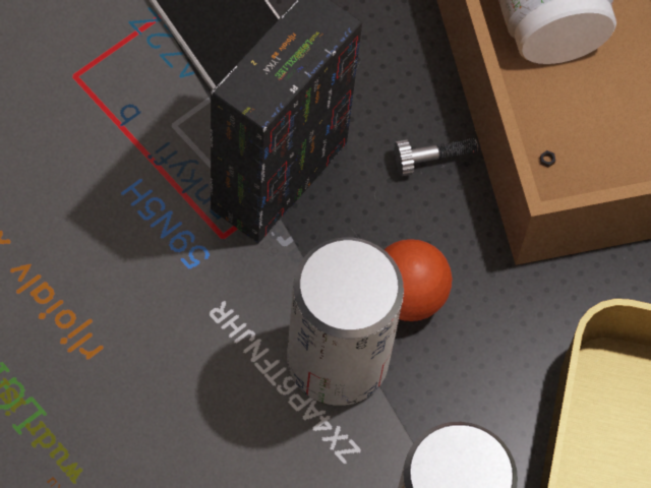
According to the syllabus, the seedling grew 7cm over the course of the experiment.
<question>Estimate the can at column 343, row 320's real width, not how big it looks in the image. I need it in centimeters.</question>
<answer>6</answer>
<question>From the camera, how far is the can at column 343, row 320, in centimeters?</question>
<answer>122</answer>
